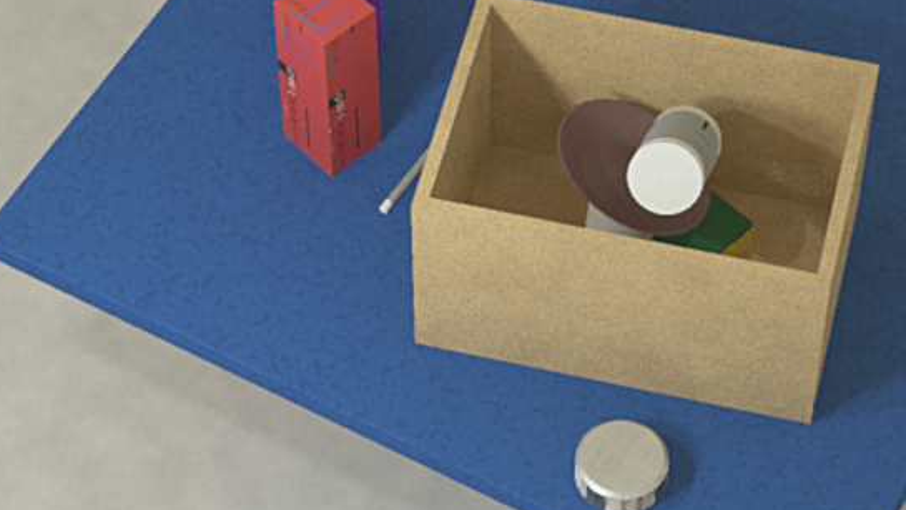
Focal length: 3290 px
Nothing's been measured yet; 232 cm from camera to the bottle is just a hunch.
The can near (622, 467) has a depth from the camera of 300 cm.
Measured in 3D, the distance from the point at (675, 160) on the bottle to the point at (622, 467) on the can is 29 cm.
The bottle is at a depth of 297 cm.
